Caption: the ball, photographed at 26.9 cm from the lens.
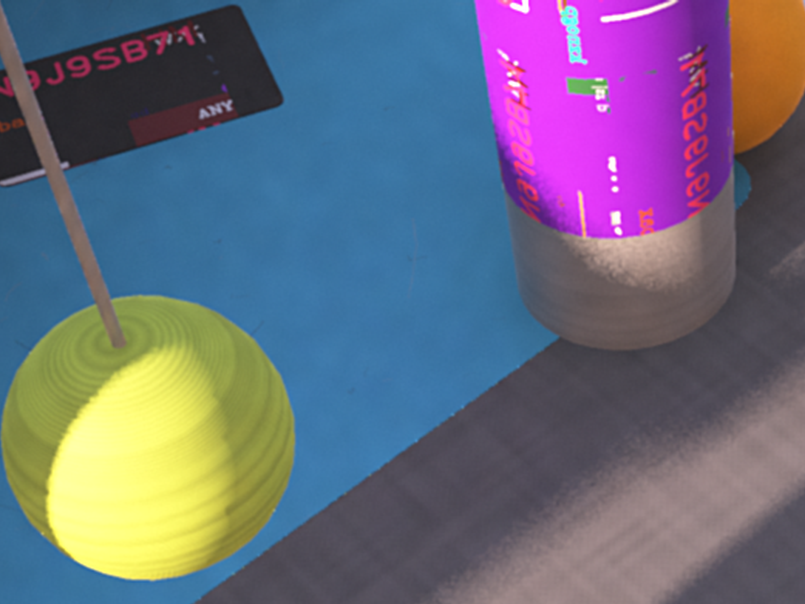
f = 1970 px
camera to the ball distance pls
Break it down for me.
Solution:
Distance: about 26.9 cm (from the question)
No estimate is needed, so the answer is 26.9 cm.
